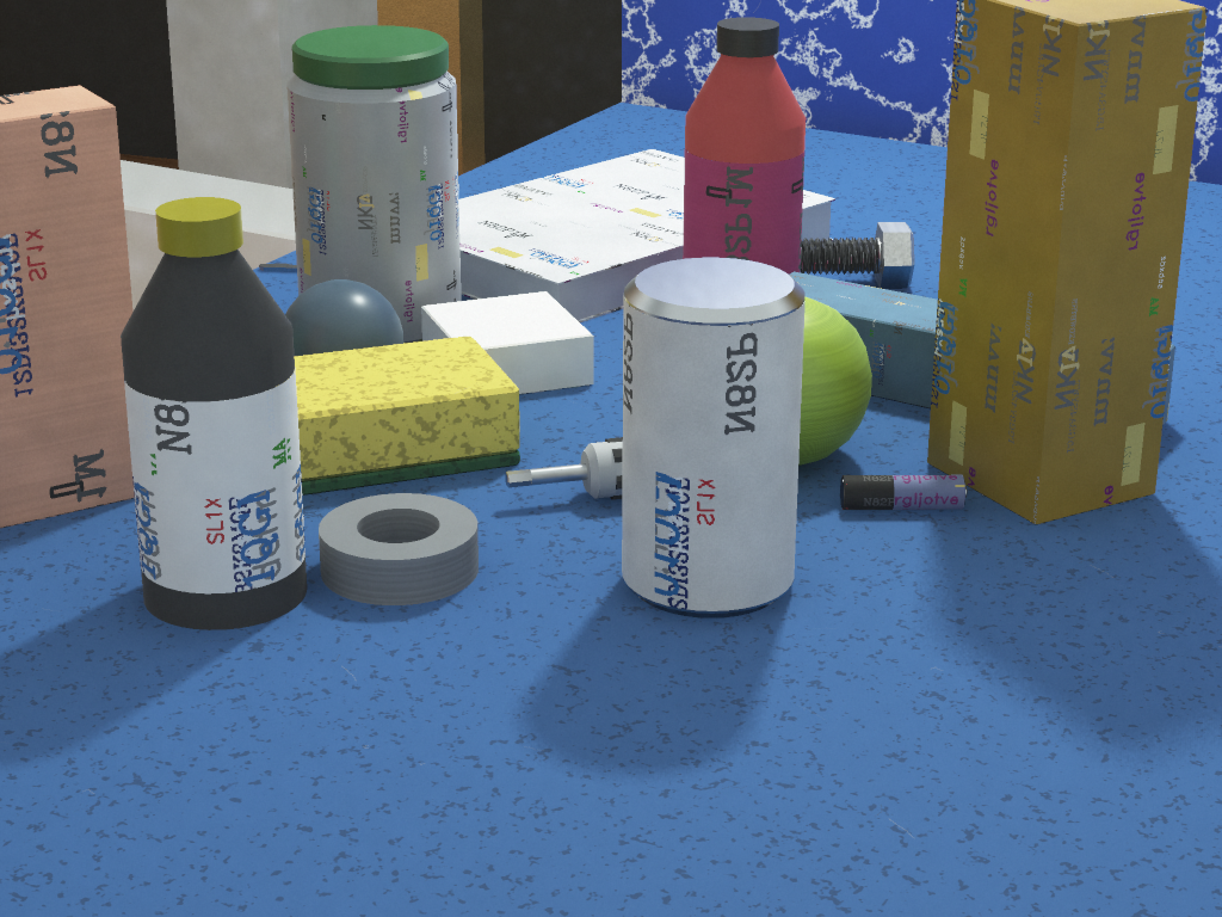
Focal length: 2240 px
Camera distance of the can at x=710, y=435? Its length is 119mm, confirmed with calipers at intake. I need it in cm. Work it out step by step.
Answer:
Real size = 11.9 cm (your figure)
Edges: (712, 617), (714, 258)
Size in the image = √((714 - 712)² + (617 - 258)²) = 359 px
Depth = focal length · real size / size in the image = 2240 · 11.9 / 359 = 74.3 cm
